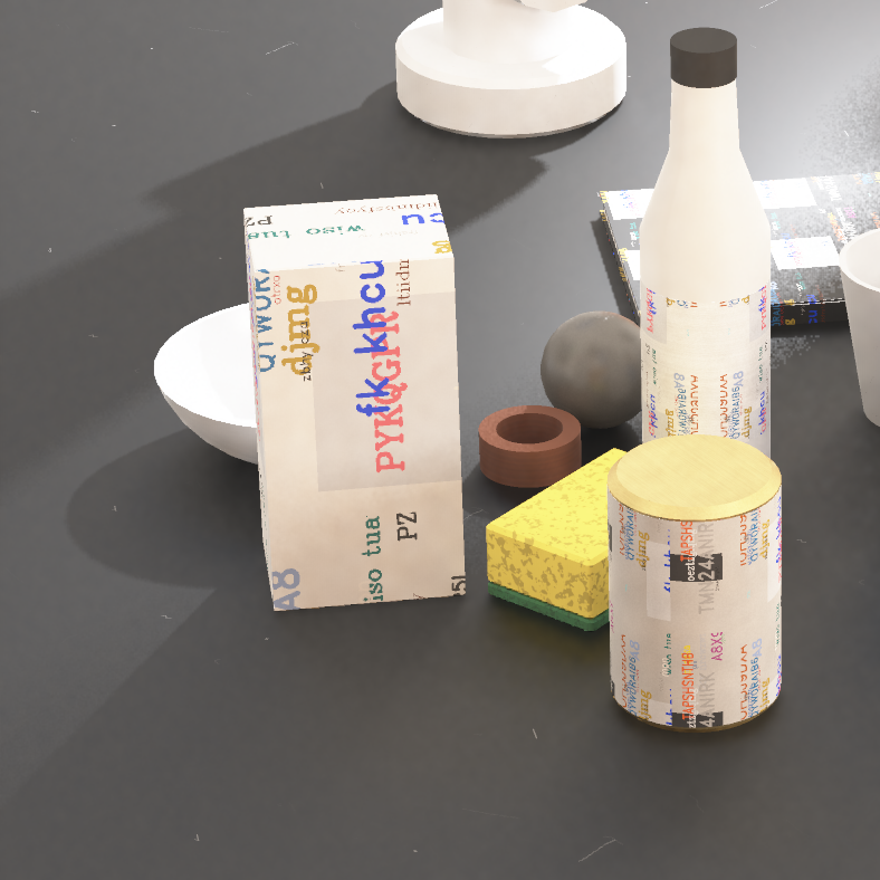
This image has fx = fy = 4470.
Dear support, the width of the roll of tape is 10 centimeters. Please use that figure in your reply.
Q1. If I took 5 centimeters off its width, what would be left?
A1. 5 centimeters.

